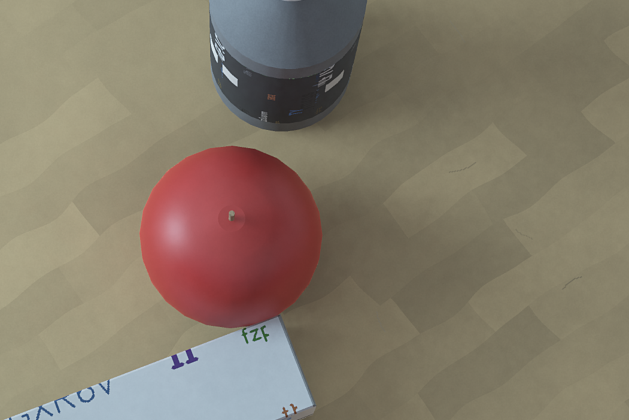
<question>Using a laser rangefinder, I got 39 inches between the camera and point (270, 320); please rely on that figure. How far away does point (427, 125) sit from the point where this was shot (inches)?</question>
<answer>about 41.9 inches</answer>
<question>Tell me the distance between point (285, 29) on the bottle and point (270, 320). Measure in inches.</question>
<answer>about 6.4 inches</answer>
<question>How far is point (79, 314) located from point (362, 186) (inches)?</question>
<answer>about 6.9 inches</answer>
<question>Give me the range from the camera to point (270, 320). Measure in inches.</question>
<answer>39 inches</answer>
